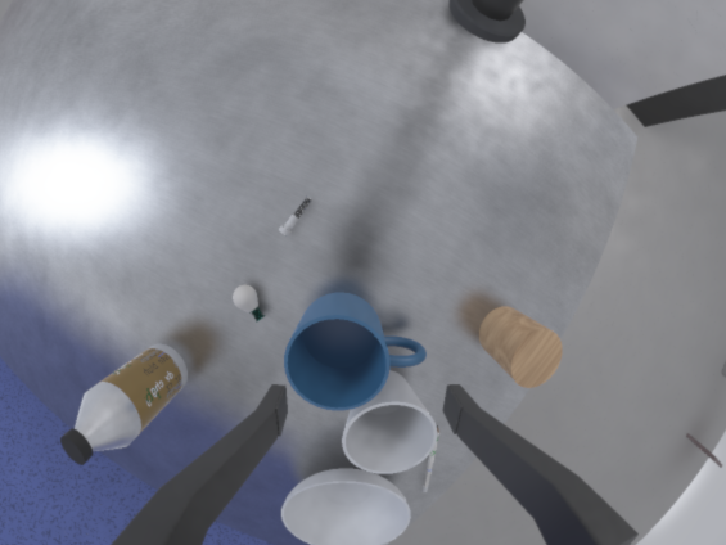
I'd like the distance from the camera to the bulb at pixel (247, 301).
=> 274mm
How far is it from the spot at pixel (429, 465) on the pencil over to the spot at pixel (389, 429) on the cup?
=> 103mm
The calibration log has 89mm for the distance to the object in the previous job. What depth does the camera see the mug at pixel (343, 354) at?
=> 304mm
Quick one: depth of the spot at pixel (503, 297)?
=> 306mm
